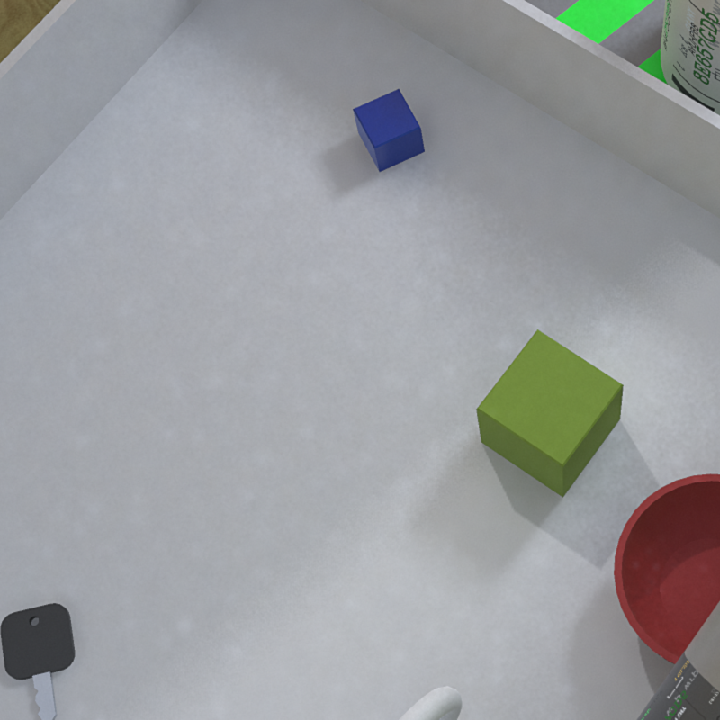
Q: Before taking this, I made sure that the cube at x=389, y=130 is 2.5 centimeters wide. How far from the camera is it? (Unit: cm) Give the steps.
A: True size = 2.5 cm (as stated)
Edges: (363, 141), (415, 118)
Size in the image = sqrt((415 - 363)^2 + (141 - 118)^2) = 57 px
Focal length ≈ 1590 px
Distance = focal length * true size / size in the image = 1590 * 2.5 / 57 = 69.7 cm
